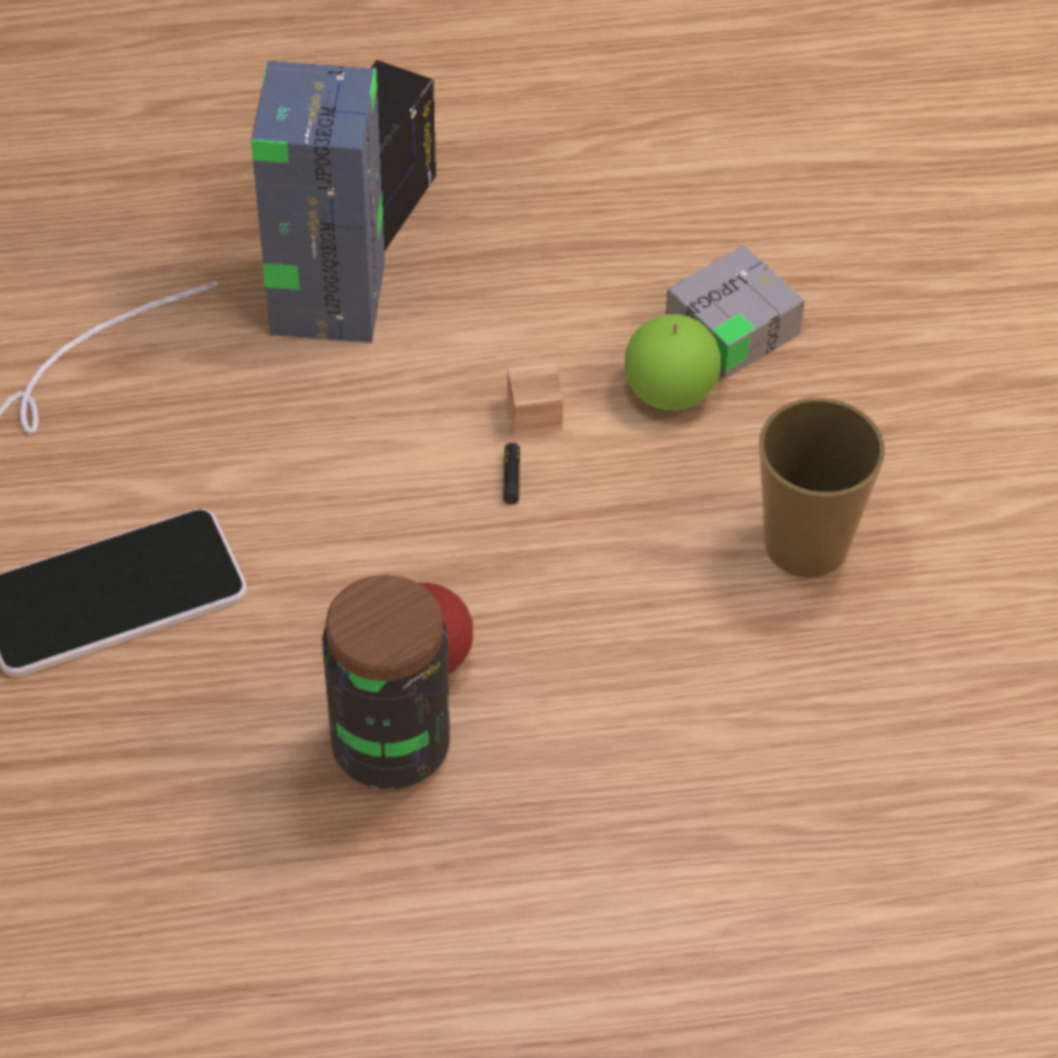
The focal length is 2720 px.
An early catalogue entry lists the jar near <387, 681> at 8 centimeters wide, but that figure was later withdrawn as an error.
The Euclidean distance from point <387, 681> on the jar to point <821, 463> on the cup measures 35 centimeters.
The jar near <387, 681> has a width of 7 centimeters.
